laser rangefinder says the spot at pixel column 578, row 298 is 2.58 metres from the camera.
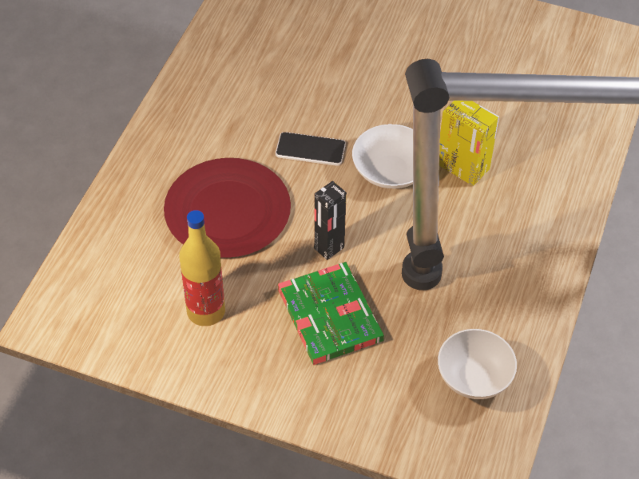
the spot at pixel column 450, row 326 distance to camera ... 2.54 metres.
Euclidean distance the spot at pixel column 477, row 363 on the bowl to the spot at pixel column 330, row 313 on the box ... 0.3 metres.
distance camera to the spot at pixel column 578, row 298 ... 2.58 metres.
